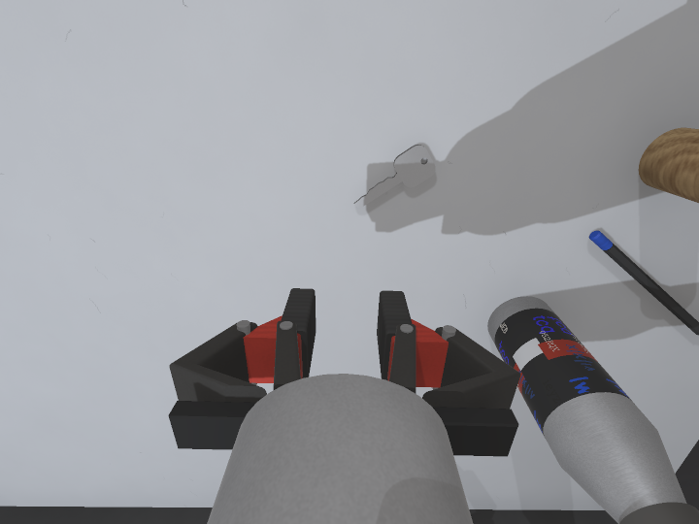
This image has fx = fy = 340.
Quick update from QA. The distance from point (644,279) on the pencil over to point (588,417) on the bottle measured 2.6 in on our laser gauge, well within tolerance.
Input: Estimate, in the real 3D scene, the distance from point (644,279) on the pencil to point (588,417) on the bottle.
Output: 2.6 in
